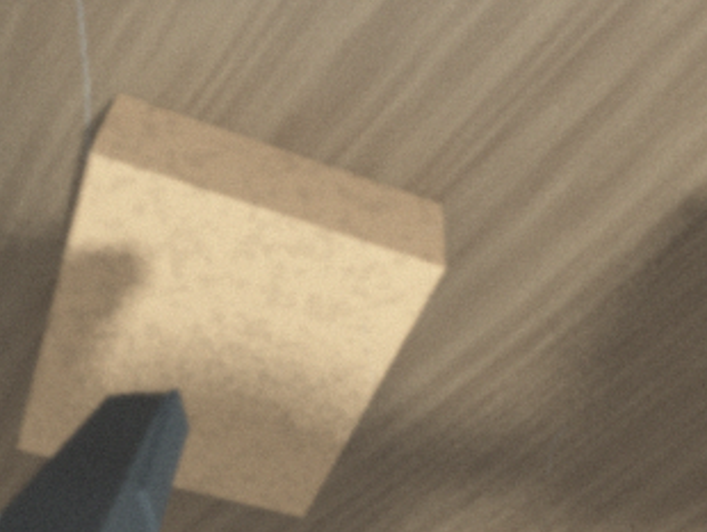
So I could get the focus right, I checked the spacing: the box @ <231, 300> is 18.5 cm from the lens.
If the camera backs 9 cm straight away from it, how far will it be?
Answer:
27.5 cm.
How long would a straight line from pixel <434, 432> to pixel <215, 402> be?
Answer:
6.3 cm.
